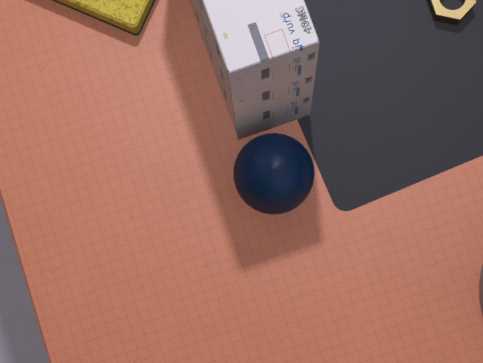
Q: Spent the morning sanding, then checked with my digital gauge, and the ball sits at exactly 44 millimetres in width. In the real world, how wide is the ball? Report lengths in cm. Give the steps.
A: True span = 4.4 cm (given)
No estimate is needed, so the answer is 4.4 cm.
